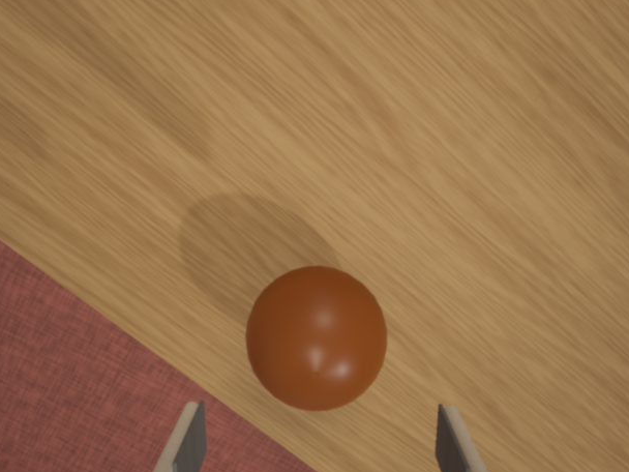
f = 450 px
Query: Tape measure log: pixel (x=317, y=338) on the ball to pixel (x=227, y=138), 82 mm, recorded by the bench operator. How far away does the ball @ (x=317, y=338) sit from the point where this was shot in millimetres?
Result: 137 mm.
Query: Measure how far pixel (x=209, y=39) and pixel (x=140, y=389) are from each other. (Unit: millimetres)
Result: 148 mm.
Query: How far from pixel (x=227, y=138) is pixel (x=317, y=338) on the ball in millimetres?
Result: 82 mm.
